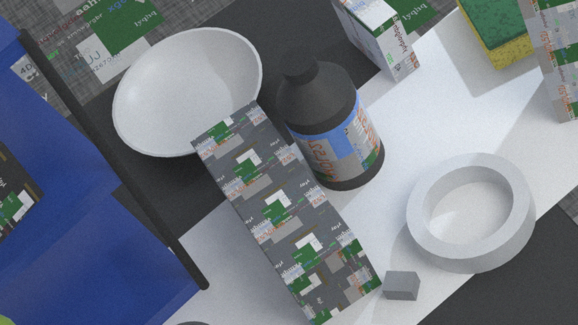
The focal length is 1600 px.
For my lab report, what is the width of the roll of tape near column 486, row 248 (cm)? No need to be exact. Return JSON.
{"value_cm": 10}
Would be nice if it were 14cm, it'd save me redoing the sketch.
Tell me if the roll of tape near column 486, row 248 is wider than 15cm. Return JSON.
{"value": false}
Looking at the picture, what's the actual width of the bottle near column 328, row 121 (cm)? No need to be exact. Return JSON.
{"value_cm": 6}
